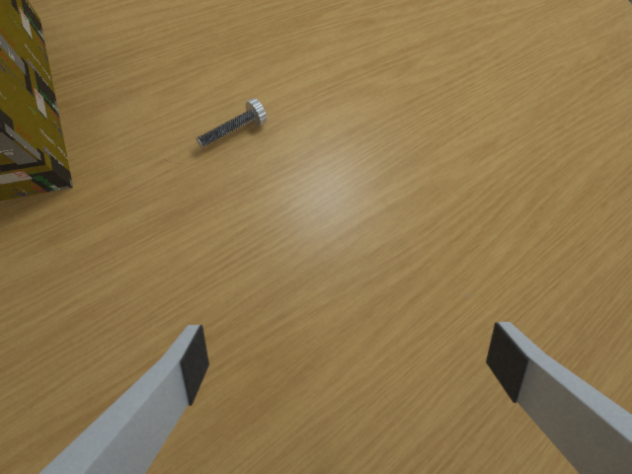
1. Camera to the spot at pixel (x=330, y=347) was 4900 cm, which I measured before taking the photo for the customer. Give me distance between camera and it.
That 4900 cm doesn't fit this picture. I'd estimate 21 cm.
